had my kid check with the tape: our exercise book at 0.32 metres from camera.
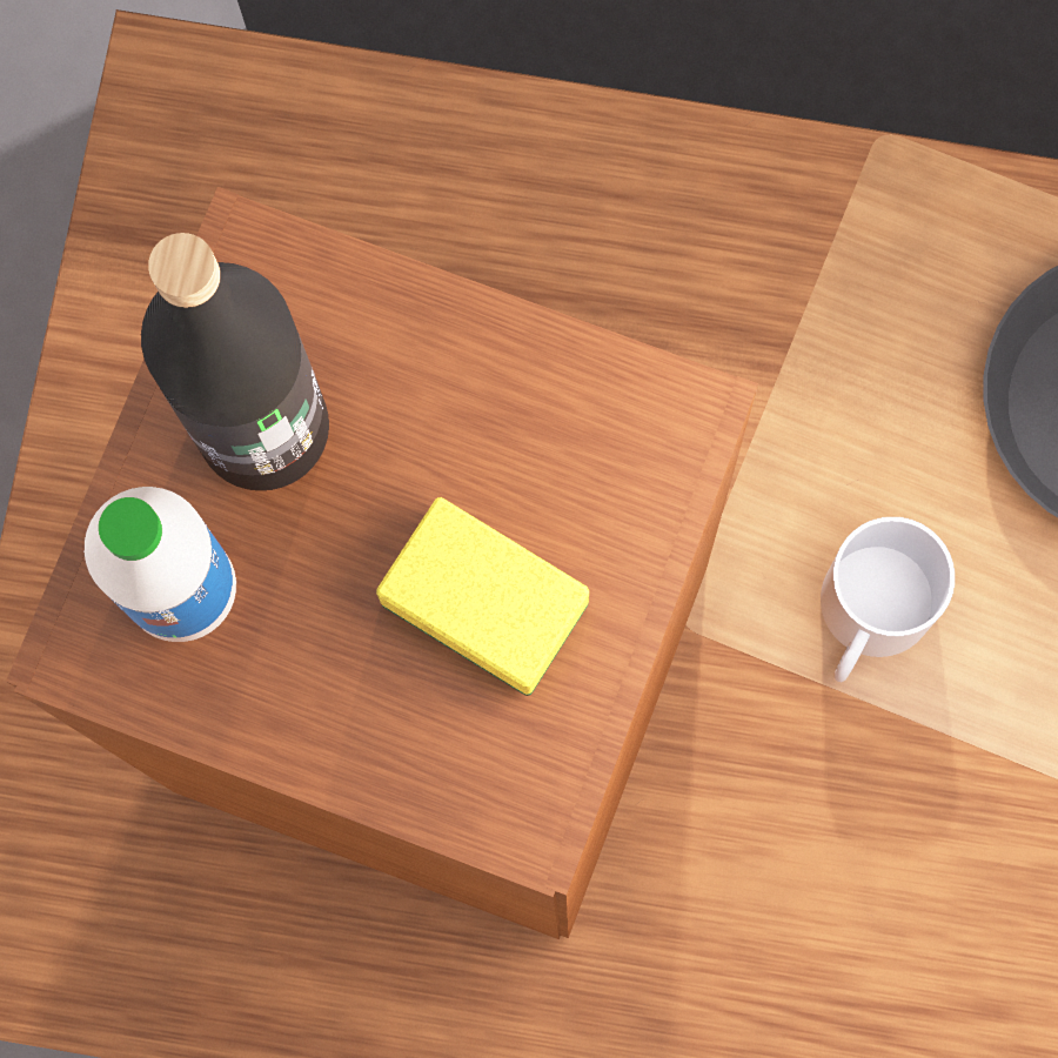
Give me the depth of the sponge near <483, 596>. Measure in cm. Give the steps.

True size ≈ 6.8 cm
Edges: (450, 648), (515, 544)
Apparent size = √((515 - 450)² + (648 - 544)²) = 123 px
Focal length ≈ 2500 px
Depth = focal length × true size / apparent size = 2500 × 6.8 / 123 = 138.2 cm
